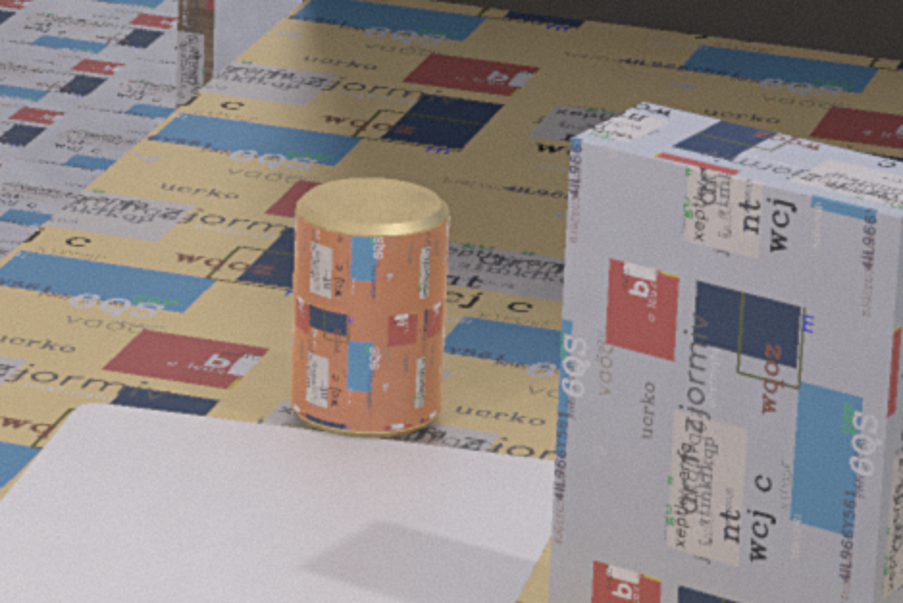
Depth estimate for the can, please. I'd estimate 2.3 metres.
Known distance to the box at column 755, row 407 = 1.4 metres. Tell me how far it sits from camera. Depth: 1.4 metres.
